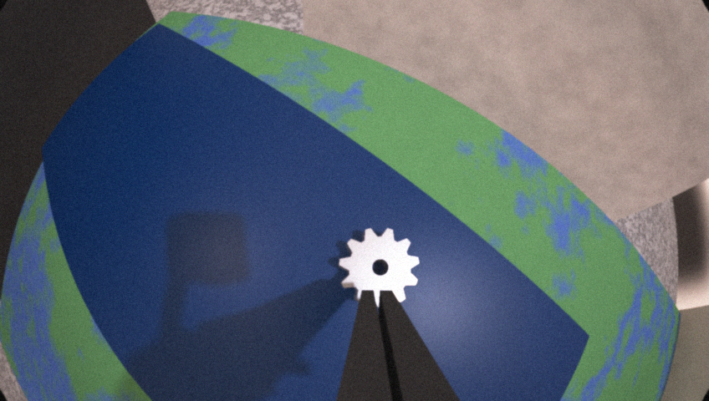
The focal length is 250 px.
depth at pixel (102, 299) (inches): 4.3
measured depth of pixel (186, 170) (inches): 5.9
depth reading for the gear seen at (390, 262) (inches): 5.2
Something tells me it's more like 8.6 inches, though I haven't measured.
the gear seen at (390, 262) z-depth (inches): 5.2
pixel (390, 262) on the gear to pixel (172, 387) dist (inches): 6.6
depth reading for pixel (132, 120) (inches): 6.2
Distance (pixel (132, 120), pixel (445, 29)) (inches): 22.1
